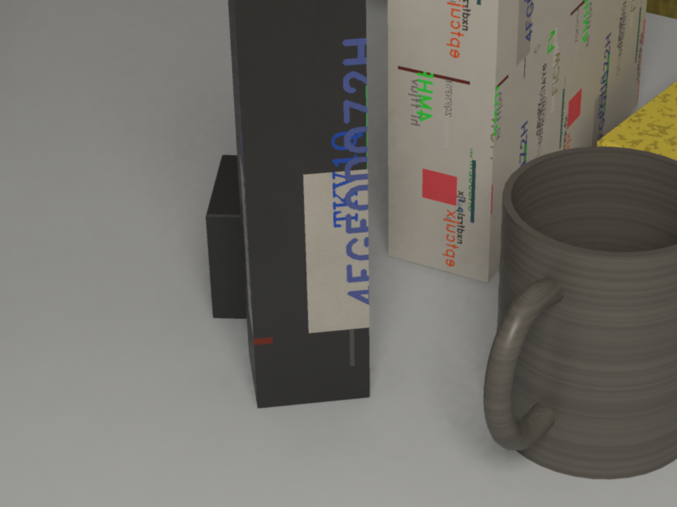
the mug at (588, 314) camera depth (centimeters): 56.6
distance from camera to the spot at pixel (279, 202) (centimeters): 59.4
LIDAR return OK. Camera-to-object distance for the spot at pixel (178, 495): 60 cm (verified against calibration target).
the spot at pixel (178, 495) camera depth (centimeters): 60
